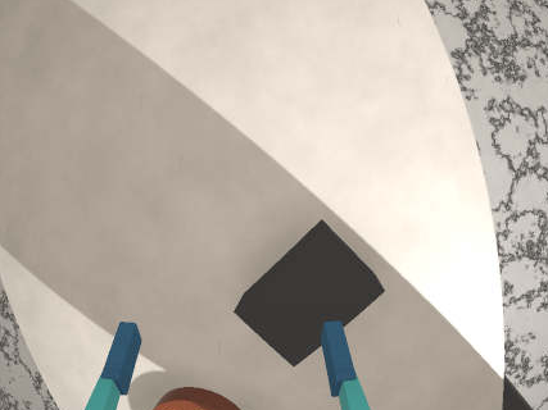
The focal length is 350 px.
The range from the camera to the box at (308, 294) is 24.4 cm.
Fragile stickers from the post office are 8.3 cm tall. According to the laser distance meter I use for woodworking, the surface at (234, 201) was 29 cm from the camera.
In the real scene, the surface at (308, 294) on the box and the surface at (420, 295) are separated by 11.1 cm, point to point.
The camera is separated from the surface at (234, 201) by 29 cm.
